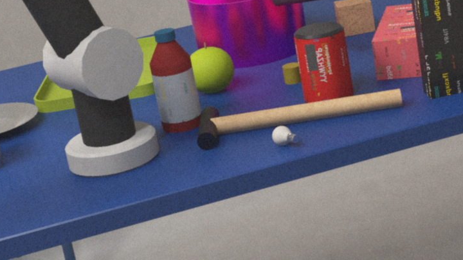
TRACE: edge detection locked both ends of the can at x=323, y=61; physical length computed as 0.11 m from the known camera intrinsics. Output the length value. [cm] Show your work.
True size = 11.0 cm, as given
There's nothing to calculate: the length is 11.0 cm.
